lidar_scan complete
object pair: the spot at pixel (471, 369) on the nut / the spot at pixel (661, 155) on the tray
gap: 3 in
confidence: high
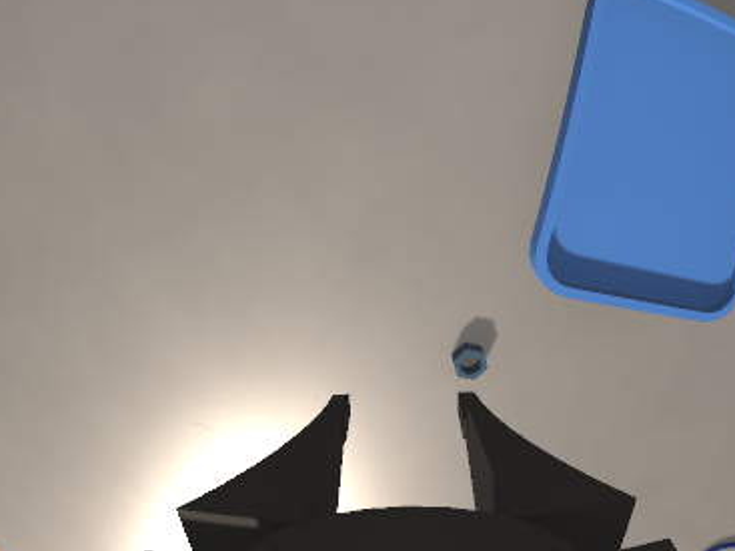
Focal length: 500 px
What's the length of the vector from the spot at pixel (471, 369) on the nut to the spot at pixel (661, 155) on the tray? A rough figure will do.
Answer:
Measured point to point, the spot at pixel (471, 369) on the nut and the spot at pixel (661, 155) on the tray are 3 in apart.
